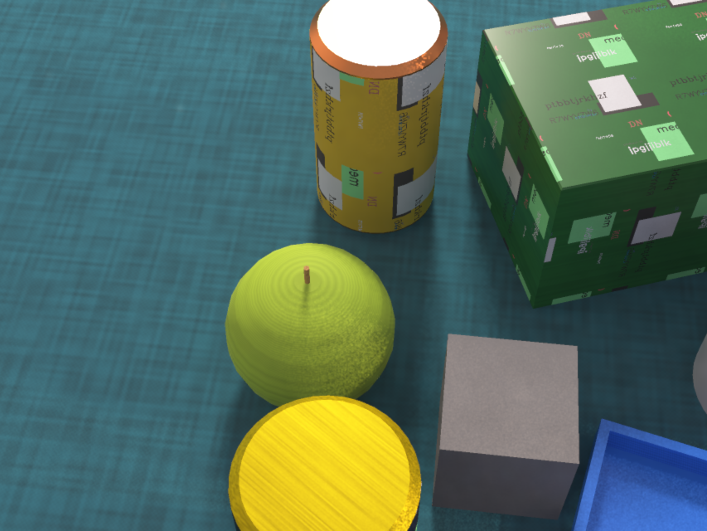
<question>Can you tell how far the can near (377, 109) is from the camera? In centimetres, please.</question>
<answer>48.7</answer>
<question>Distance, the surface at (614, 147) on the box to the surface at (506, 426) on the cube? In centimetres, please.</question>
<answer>14.2</answer>
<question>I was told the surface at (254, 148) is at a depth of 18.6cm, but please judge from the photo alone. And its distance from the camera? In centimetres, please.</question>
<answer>60.6</answer>
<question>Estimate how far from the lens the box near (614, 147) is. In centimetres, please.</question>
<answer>47.5</answer>
